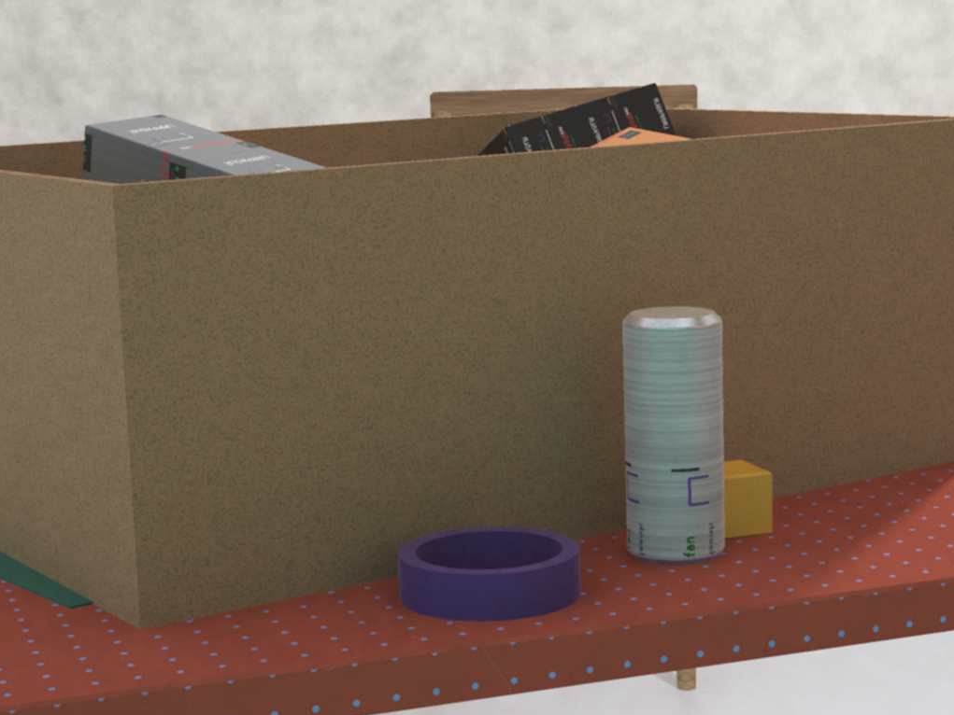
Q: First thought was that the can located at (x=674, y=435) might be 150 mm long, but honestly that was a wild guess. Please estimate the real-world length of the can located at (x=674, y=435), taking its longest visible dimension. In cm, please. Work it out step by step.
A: Distance from the camera ≈ 108.8 cm
Opposite edges: (671, 306), (676, 565)
Size in the image = √((676 - 671)² + (565 - 306)²) = 259 px
Focal length ≈ 2040 px
Actual size = distance from the camera · size in the image / focal length = 108.8 · 259 / 2040 = 13.8 cm
